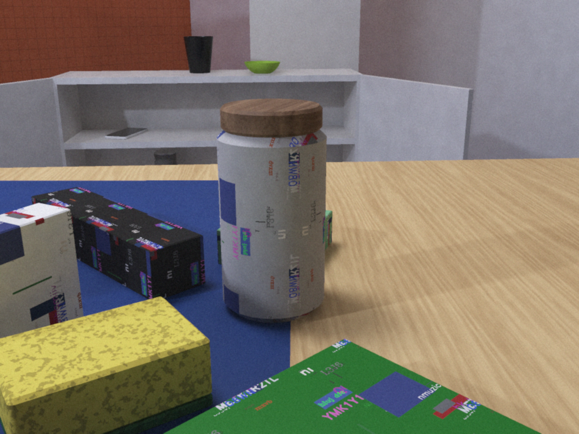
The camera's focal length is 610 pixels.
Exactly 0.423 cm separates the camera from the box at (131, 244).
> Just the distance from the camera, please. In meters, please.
Roughly 0.423 m. The 0.423 cm figure must have the wrong number or unit.
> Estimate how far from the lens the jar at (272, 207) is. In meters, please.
~0.361 m
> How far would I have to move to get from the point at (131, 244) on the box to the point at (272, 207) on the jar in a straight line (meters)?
~0.12 m
